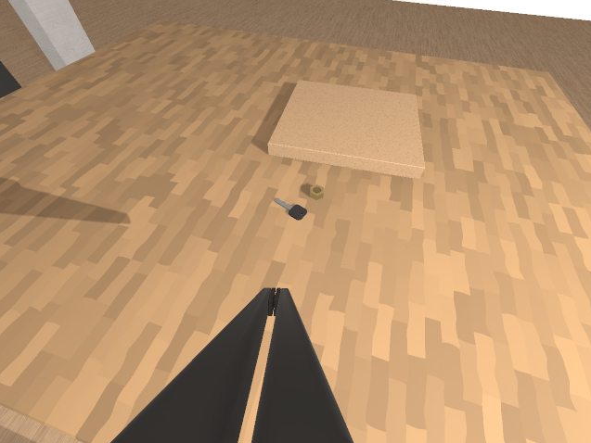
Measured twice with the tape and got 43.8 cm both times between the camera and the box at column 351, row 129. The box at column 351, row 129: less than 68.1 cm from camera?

Yes.

